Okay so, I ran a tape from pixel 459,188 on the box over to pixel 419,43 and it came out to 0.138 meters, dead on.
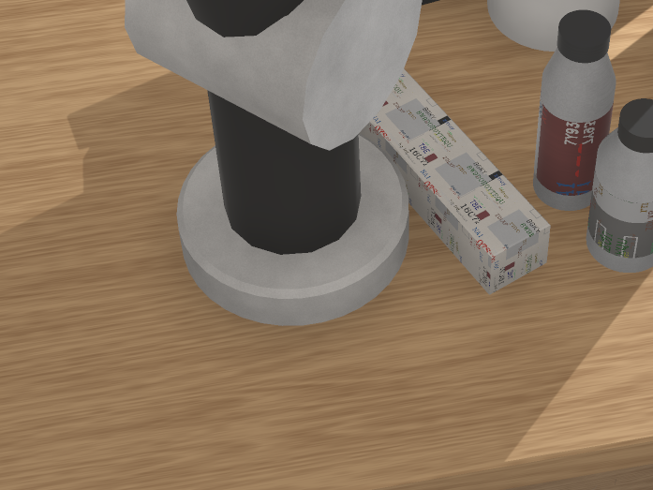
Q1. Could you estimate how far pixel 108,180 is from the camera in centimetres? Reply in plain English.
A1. The depth is 86.4 cm.

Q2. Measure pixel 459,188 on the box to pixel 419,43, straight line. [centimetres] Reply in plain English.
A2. 13.8 cm, as you mentioned.

